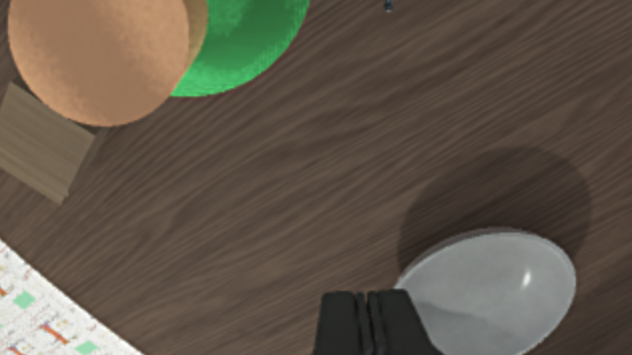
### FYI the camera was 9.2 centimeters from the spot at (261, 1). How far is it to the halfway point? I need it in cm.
4.6 centimeters.

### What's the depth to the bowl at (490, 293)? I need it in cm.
Around 31.7 centimeters.

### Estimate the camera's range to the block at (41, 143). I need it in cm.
Around 20.2 centimeters.

